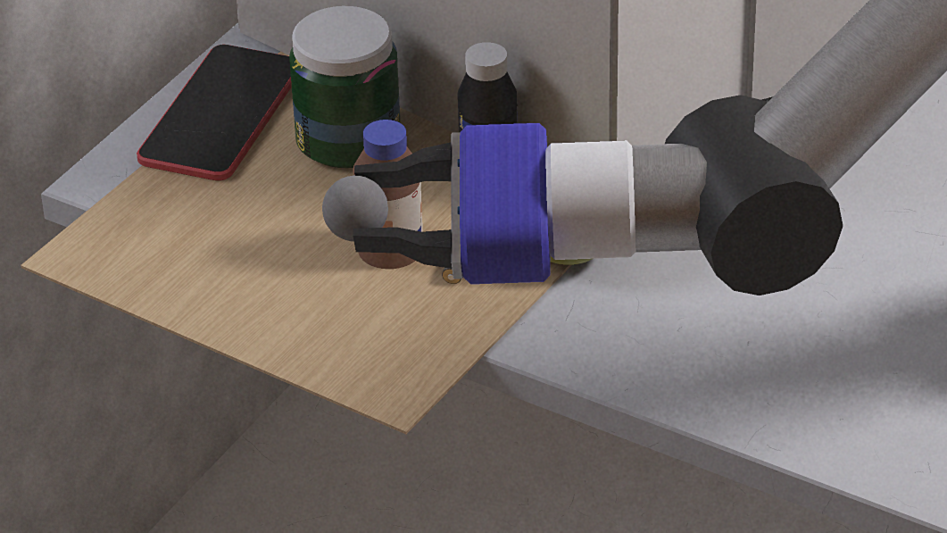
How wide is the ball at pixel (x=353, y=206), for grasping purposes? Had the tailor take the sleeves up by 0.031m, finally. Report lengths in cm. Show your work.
Distance from the camera ≈ 173.9 cm
Opposite edges: (324, 221), (382, 192)
Apparent size = √((382 - 324)² + (221 - 192)²) = 65 px
Focal length ≈ 2900 px
Real size = distance from the camera · apparent size / focal length = 173.9 · 65 / 2900 = 3.9 cm
